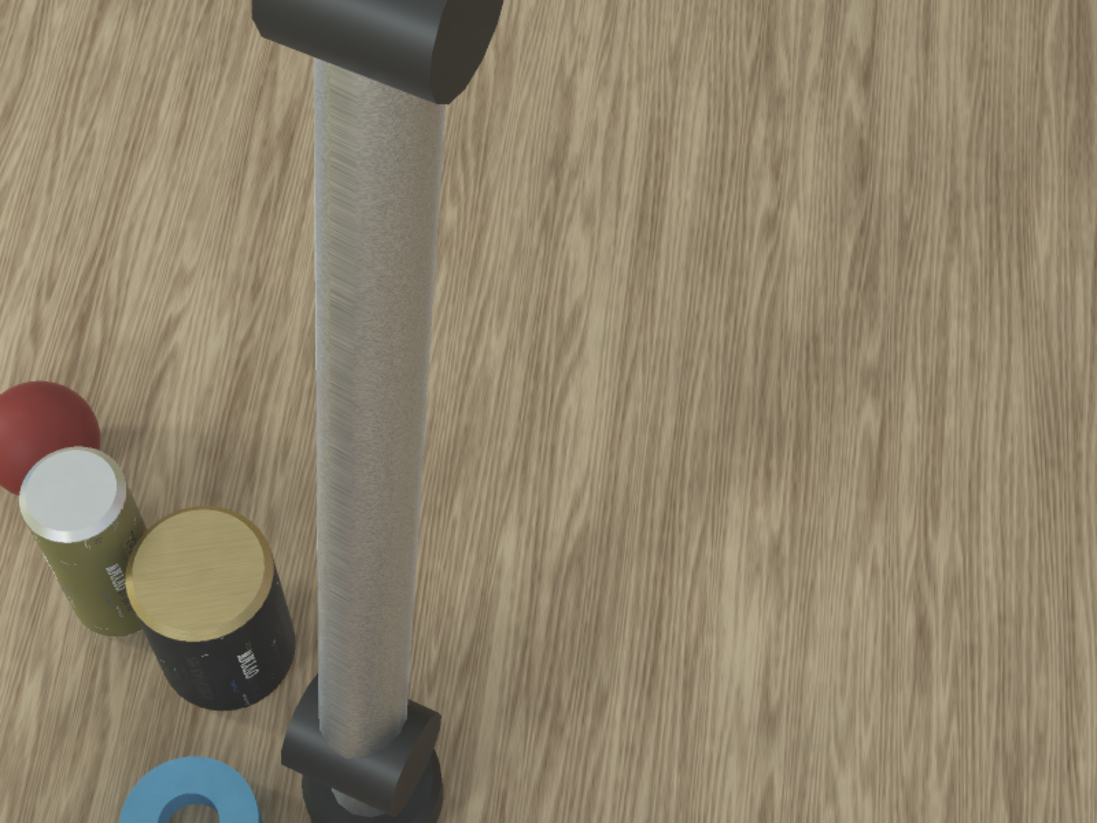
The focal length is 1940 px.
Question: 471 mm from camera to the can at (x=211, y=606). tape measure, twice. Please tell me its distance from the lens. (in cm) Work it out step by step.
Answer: Depth = 47.1 cm (given)
There's nothing to calculate: the depth is 47.1 cm.
